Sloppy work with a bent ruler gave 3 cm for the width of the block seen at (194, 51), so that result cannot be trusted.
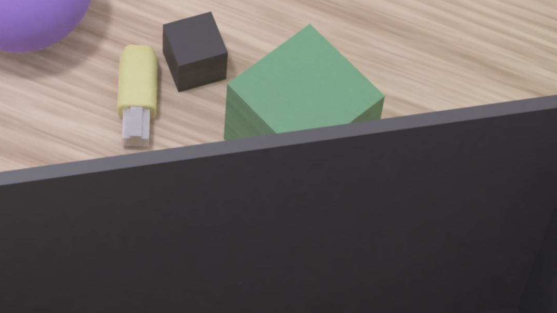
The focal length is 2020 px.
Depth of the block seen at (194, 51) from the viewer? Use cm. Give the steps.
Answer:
Actual size ≈ 2.7 cm
Endpoints: (166, 59), (223, 43)
Apparent size = sqrt((223 - 166)^2 + (59 - 43)^2) = 59 px
Depth = focal length * actual size / apparent size = 2020 * 2.7 / 59 = 92.4 cm
